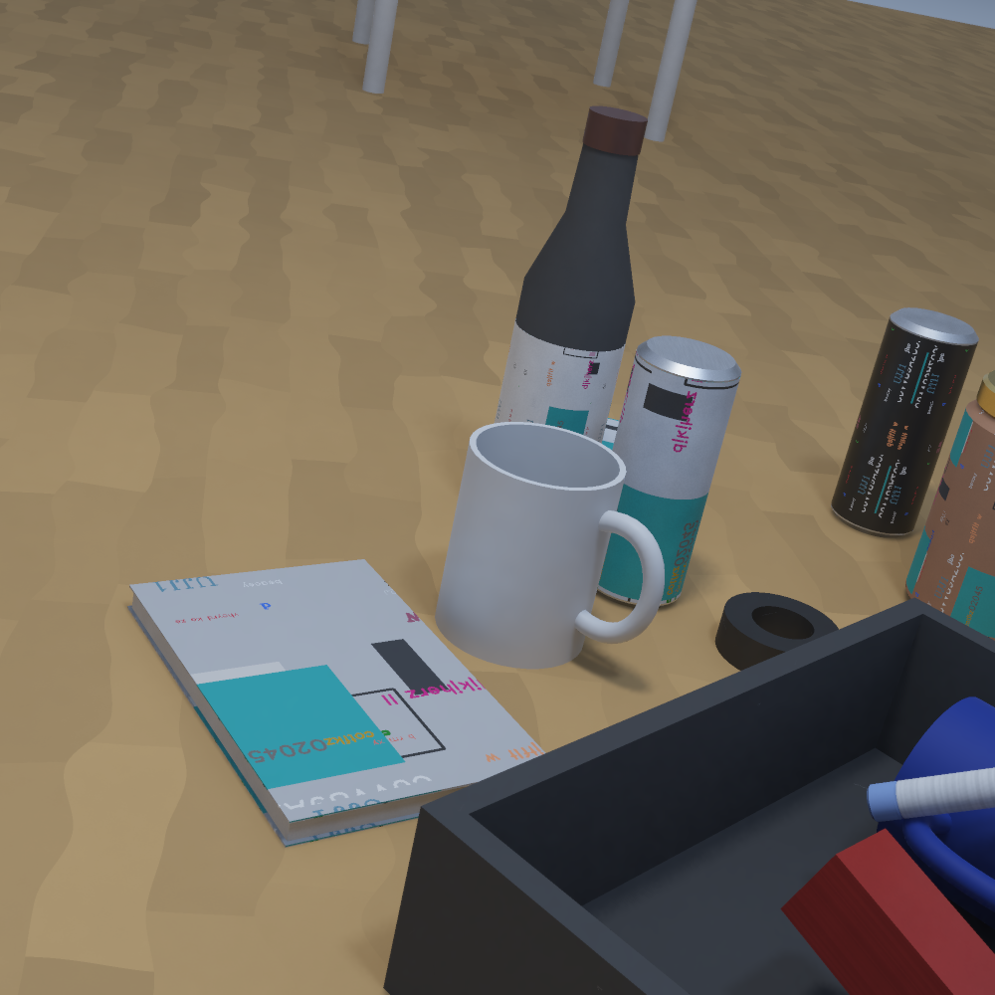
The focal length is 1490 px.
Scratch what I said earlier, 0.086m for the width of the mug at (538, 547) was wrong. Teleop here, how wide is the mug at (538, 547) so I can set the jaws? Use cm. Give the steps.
Distance from the camera: about 67.8 cm
Edge pixels: (452, 531), (664, 573)
Span in the image = sqrt((664 - 452)^2 + (573 - 531)^2) = 216 px
Actual span = distance from the camera * span in the image / focal length = 67.8 * 216 / 1490 = 9.8 cm
